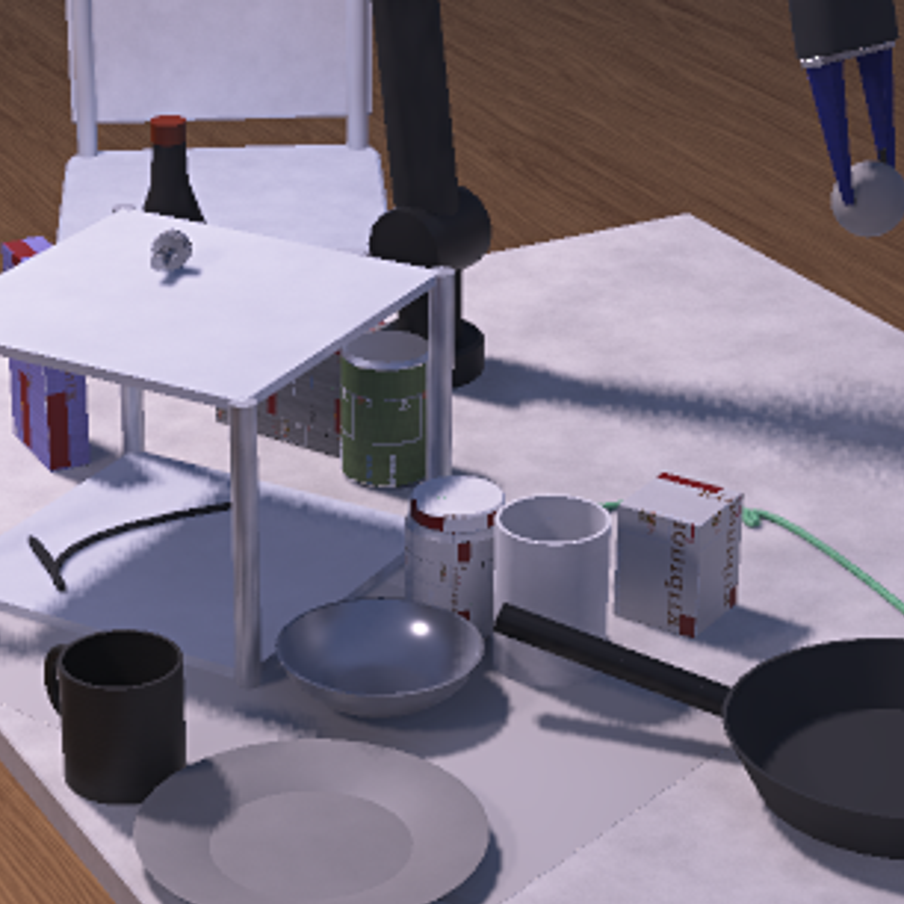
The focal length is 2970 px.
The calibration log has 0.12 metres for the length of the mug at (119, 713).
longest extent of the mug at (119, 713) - 0.12 metres.
